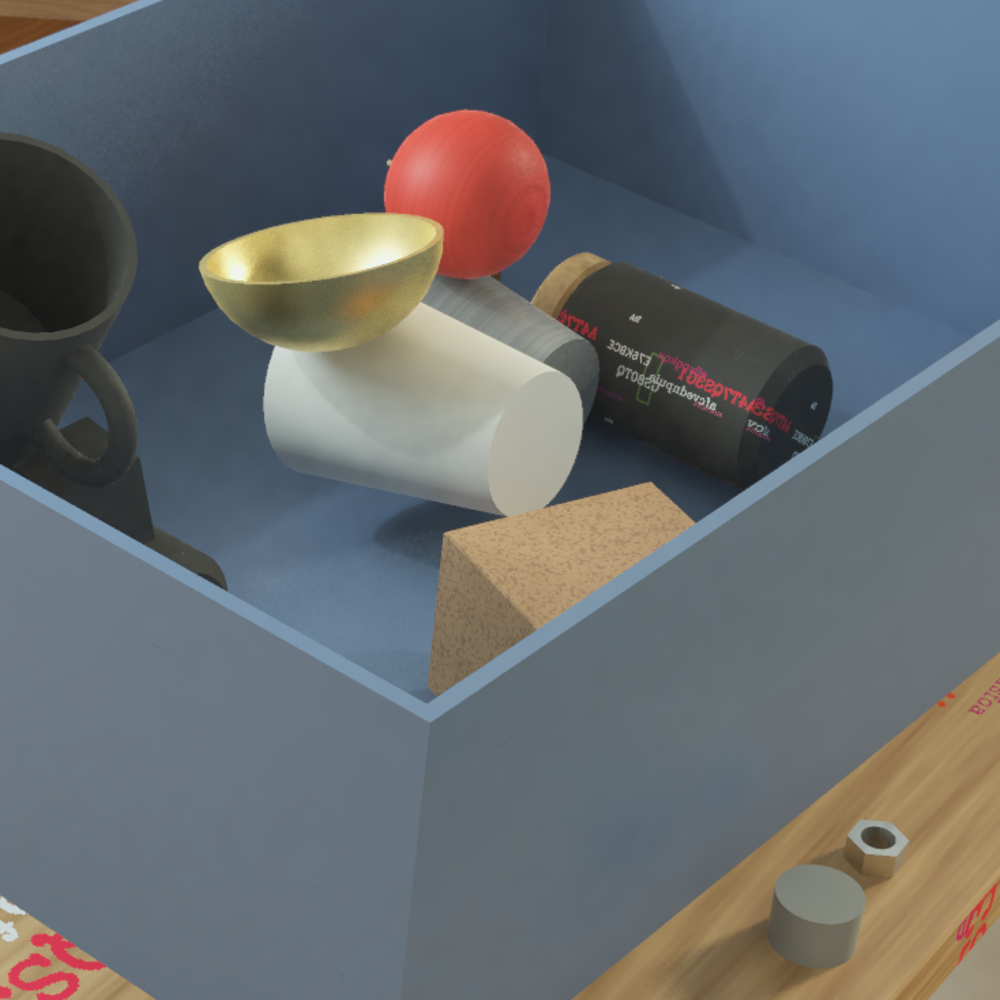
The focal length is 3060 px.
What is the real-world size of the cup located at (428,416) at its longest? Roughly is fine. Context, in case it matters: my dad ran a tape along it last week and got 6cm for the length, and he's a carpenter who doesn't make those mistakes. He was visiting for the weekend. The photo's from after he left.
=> 6cm
